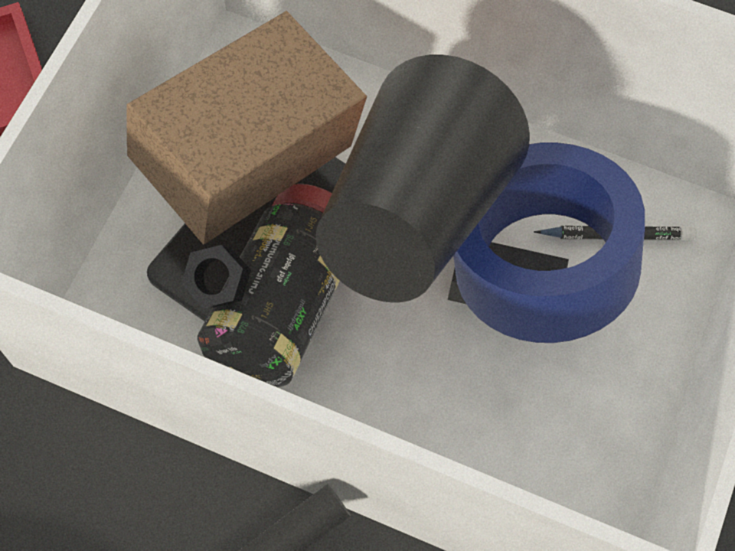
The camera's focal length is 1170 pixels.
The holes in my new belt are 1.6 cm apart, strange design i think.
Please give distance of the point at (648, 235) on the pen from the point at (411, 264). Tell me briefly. It comes to 25.8 cm.
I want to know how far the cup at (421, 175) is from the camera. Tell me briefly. 56.7 cm, roughly.
